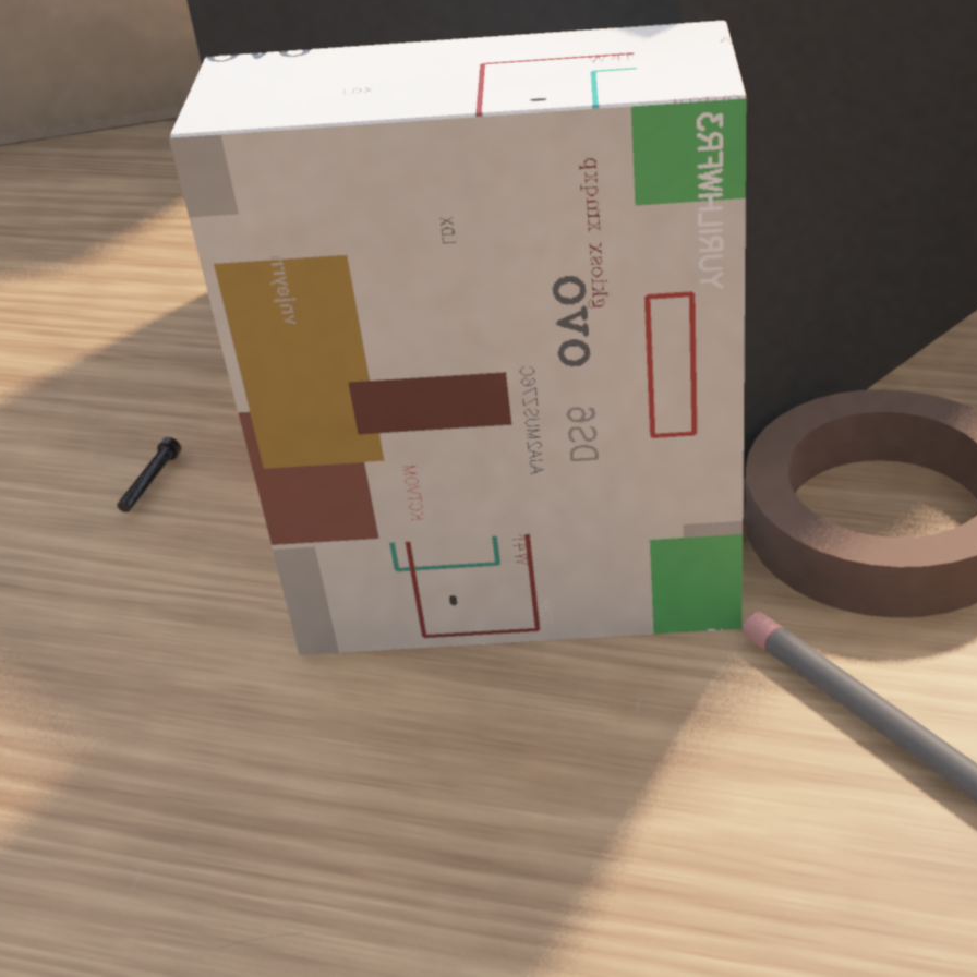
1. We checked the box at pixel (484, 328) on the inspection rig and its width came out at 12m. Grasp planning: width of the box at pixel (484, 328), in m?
About 0.157m, going by the photo. Is 12m a typo?
